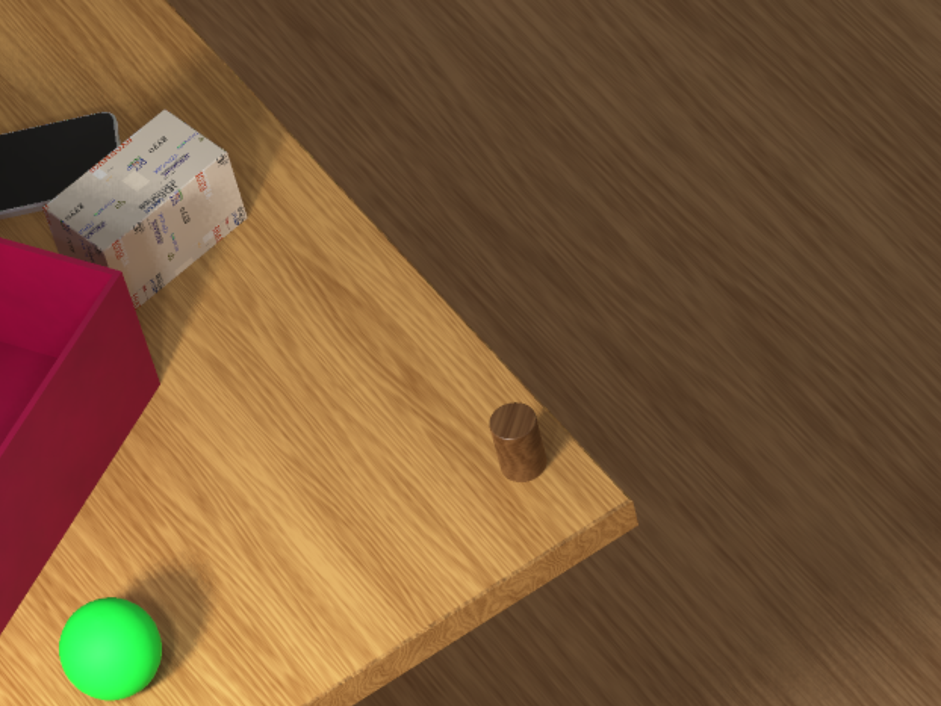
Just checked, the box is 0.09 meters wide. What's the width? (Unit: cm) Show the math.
Real size = 9.0 cm (your figure)
There's nothing to calculate: the width is 9.0 cm.
